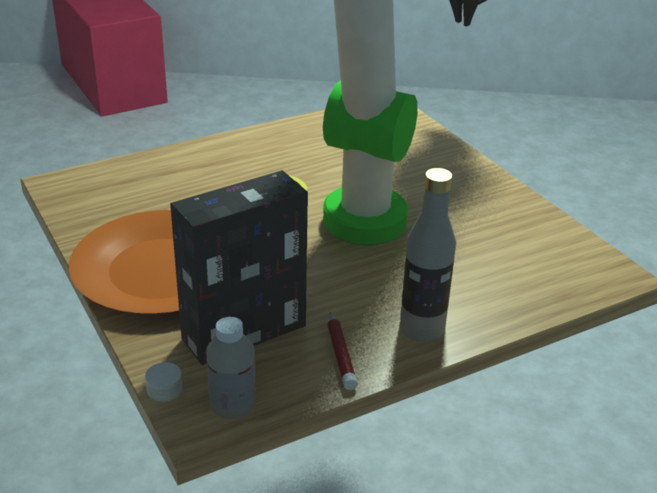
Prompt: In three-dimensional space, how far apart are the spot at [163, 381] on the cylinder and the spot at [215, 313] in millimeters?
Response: 102 mm

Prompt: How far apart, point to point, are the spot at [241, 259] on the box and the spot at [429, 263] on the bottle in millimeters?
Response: 228 mm

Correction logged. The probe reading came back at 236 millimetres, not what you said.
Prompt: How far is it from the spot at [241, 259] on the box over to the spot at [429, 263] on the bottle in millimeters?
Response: 236 mm

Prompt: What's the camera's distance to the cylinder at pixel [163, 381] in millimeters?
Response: 1121 mm

